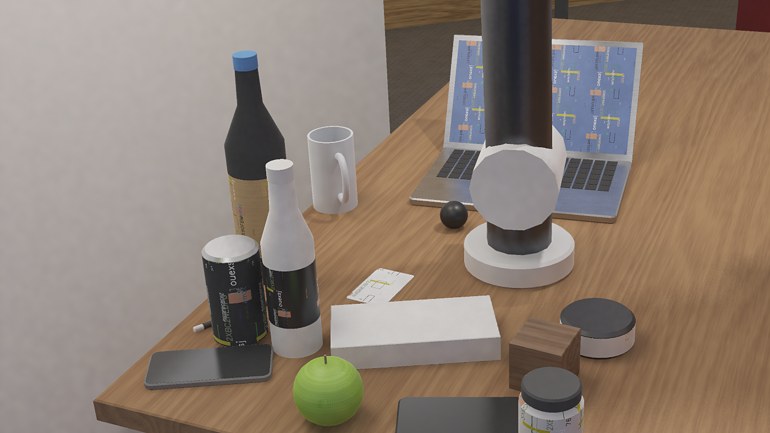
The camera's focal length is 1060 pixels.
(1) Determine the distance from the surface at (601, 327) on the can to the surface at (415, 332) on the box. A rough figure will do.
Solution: 0.21 m.
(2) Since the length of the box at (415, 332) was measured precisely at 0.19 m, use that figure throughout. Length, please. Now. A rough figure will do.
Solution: 0.19 m.
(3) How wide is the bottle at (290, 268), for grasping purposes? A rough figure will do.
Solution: 0.06 m.
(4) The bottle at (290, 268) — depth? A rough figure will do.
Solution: 1.18 m.
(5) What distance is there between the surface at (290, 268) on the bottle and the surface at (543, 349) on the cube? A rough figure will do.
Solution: 0.29 m.
